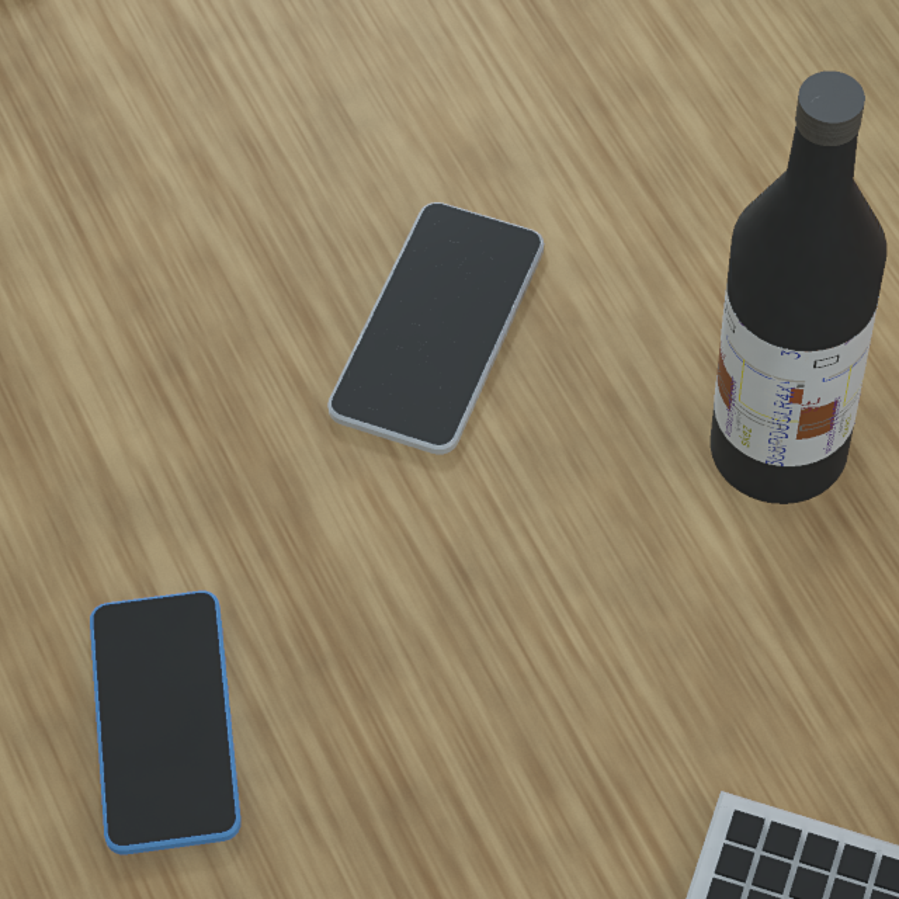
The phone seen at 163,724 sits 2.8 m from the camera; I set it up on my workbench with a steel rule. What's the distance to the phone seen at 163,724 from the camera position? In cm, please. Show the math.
Depth: about 280.0 cm, as given
Answer: 280.0 cm
